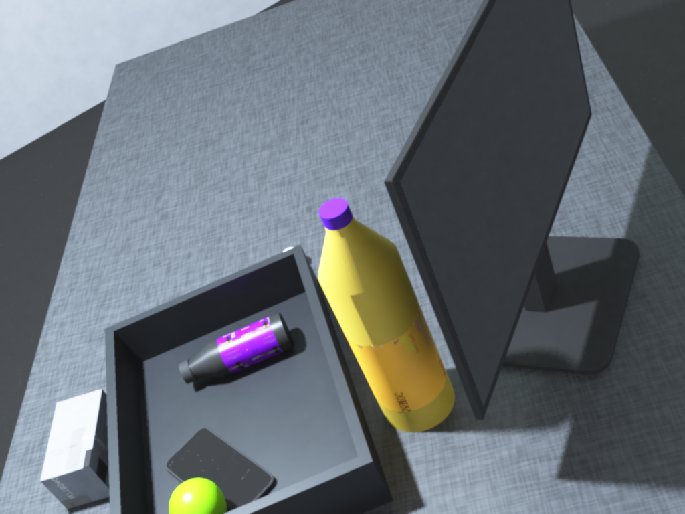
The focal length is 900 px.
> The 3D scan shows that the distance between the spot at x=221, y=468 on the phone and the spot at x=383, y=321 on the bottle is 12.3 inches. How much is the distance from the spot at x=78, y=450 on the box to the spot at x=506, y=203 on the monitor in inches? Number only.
23.9
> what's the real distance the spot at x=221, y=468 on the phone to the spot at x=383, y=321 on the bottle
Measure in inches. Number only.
12.3
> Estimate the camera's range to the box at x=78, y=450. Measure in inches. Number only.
43.8
